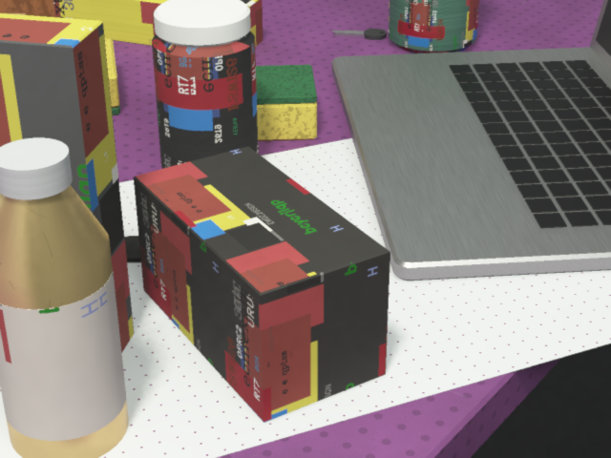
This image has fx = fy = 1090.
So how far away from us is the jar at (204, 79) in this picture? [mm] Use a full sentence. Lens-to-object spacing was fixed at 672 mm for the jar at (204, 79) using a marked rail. The distance from the camera to the jar at (204, 79) is 672 mm.
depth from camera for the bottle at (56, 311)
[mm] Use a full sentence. The depth at the bottle at (56, 311) is 444 mm.
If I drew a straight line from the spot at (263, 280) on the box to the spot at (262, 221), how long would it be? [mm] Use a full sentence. From the spot at (263, 280) on the box to the spot at (262, 221) it is 53 mm.
